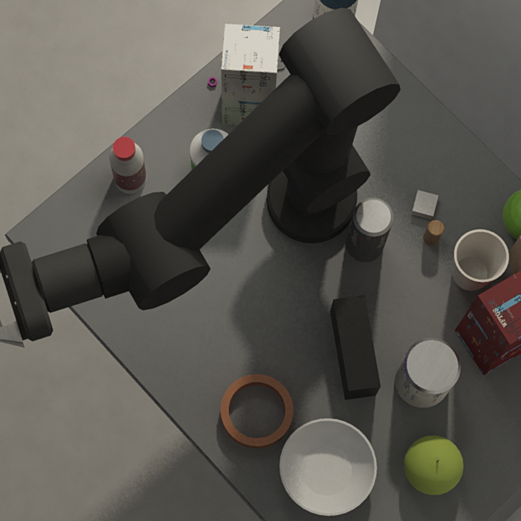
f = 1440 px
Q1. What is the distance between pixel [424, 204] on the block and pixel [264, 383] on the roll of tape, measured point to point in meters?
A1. 0.34

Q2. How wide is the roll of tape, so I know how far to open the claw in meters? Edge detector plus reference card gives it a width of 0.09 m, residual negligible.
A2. 0.09

